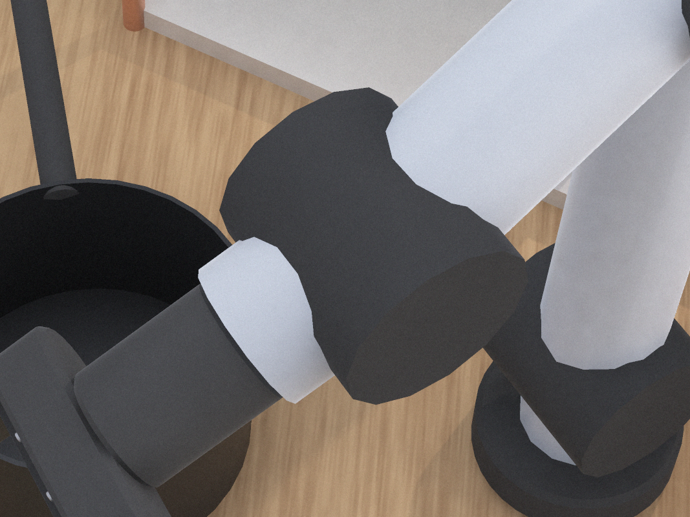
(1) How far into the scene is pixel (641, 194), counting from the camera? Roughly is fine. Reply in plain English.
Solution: Measured from the camera, pixel (641, 194) is 45 inches away.
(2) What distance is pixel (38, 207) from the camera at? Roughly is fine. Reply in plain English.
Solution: Measured from the camera, pixel (38, 207) is 54 inches away.
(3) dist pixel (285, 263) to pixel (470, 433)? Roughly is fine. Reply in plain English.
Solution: In the real scene, pixel (285, 263) and pixel (470, 433) are separated by 17 inches, point to point.
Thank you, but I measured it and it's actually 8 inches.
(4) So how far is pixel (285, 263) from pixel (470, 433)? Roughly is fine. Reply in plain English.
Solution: Measured in 3D, the distance from pixel (285, 263) to pixel (470, 433) is 8 inches.
